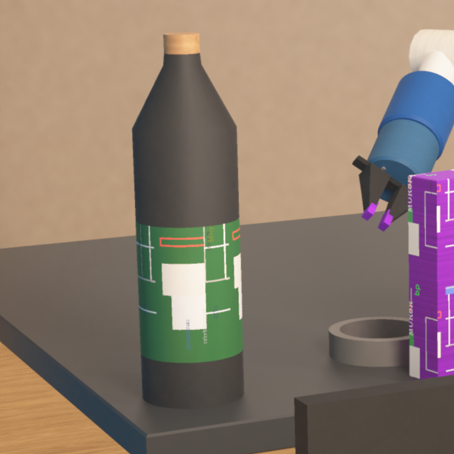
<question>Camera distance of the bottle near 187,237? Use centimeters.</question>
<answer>147 cm</answer>
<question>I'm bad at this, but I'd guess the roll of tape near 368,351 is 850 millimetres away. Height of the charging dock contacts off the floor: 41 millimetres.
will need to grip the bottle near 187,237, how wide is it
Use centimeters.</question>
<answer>9 cm</answer>
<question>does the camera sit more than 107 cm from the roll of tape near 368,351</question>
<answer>yes</answer>
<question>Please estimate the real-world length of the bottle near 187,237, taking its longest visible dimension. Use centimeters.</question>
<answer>31 cm</answer>
